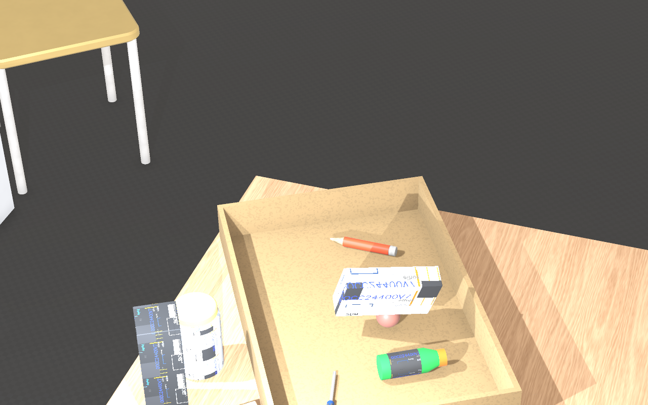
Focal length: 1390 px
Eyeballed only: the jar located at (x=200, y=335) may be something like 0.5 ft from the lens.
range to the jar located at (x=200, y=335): 7.5 ft
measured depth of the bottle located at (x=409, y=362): 7.6 ft
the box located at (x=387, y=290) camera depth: 7.7 ft
